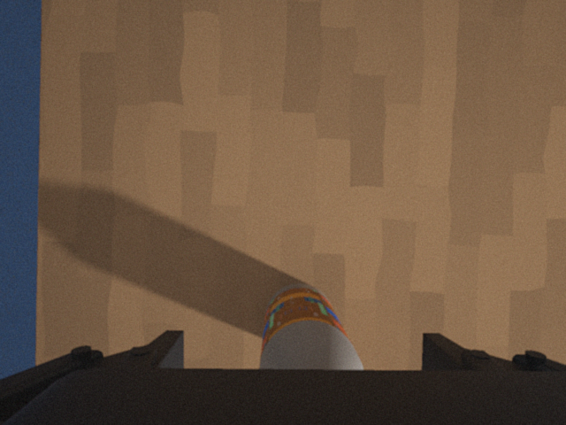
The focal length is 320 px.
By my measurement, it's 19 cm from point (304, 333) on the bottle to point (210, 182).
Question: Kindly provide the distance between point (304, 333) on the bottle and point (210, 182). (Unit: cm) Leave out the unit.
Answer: 19

